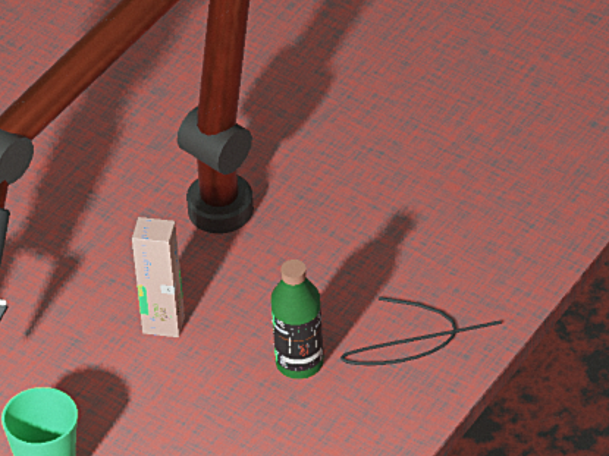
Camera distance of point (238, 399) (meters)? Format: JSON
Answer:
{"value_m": 4.49}
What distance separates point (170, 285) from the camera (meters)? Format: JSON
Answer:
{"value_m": 4.49}
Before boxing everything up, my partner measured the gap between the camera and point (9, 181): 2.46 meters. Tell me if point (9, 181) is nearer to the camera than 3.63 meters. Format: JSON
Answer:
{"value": true}
